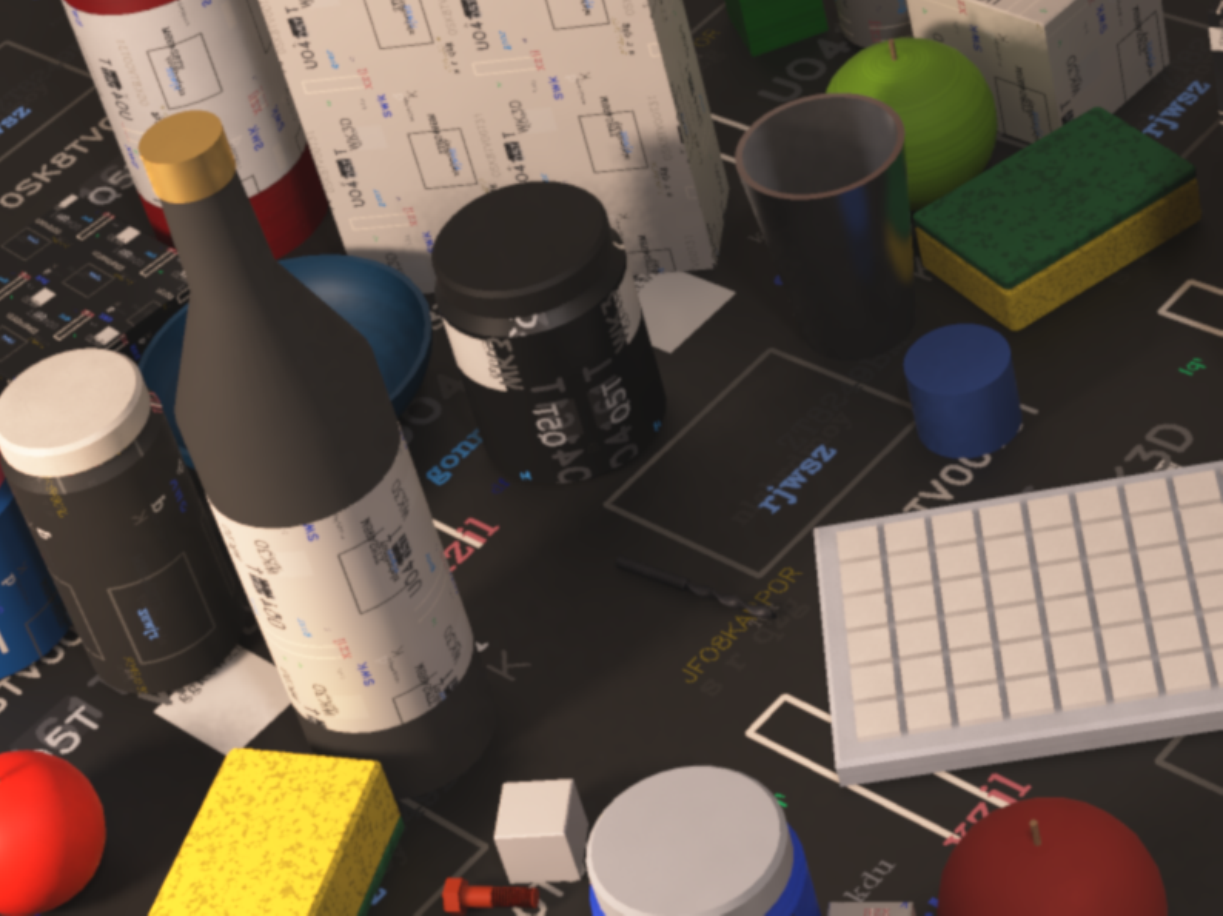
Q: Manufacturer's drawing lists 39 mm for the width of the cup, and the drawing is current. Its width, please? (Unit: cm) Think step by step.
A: Real size = 3.9 cm (given)
Answer: 3.9 cm
